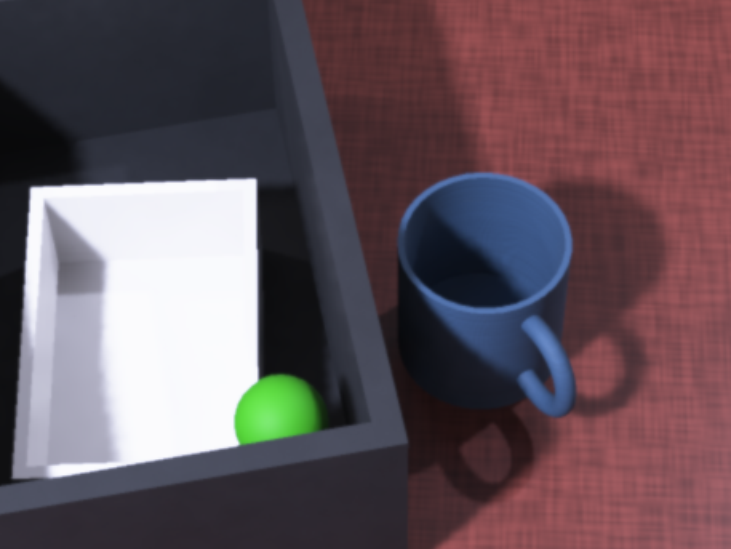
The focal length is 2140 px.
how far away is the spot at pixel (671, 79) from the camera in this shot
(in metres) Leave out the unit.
1.169
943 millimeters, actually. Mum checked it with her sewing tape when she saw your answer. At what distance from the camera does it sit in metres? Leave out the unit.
0.943
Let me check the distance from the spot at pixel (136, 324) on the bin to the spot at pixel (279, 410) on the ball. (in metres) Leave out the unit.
0.131
